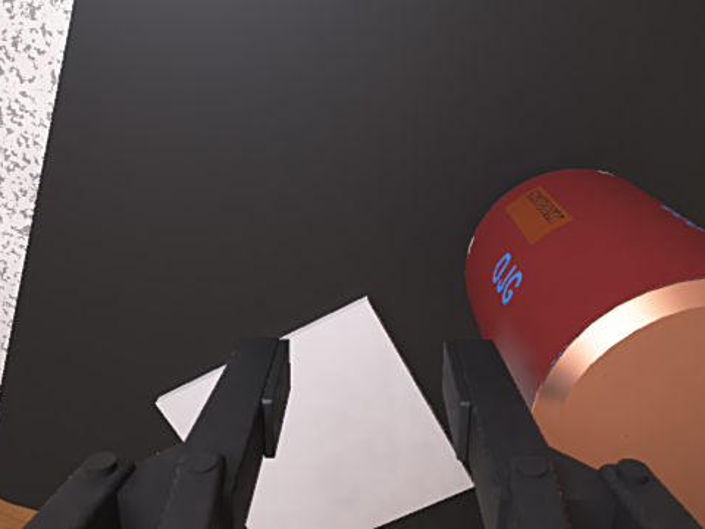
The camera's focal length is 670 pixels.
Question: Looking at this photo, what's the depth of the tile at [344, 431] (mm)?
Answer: About 269 millimeters.

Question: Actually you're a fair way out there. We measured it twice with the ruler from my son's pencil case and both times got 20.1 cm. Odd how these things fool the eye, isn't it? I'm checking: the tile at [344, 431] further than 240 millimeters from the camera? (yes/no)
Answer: No.

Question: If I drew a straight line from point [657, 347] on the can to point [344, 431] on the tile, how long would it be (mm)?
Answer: About 117 millimeters.

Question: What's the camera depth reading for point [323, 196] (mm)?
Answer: About 179 millimeters.

